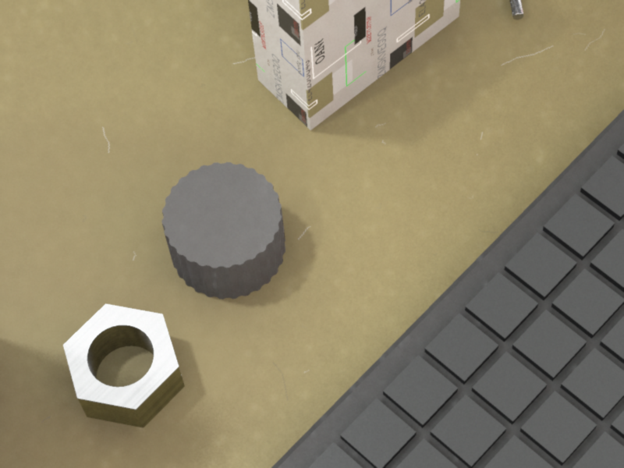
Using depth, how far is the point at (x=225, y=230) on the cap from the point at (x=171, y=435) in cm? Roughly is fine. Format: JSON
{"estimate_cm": 7}

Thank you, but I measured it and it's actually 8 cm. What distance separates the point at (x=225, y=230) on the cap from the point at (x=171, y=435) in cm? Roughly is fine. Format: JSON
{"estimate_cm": 8}

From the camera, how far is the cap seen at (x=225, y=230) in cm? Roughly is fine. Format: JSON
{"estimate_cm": 56}

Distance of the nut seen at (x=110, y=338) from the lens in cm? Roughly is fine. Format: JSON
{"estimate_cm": 56}

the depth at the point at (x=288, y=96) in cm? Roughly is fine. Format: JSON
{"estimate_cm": 61}

